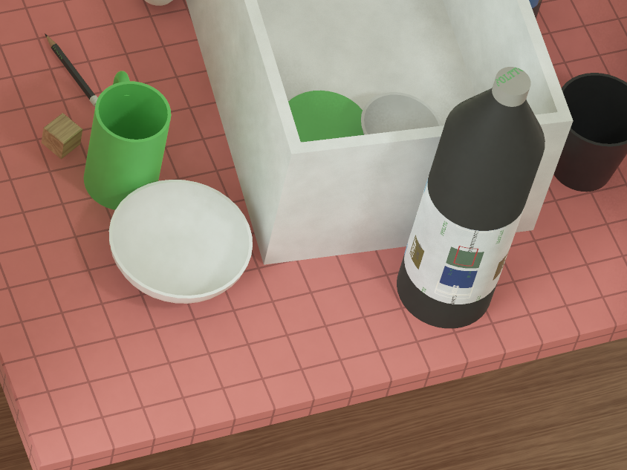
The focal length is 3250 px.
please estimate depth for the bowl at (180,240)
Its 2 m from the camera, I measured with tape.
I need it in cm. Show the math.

Distance = 200.0 cm (given)
Answer: 200.0 cm
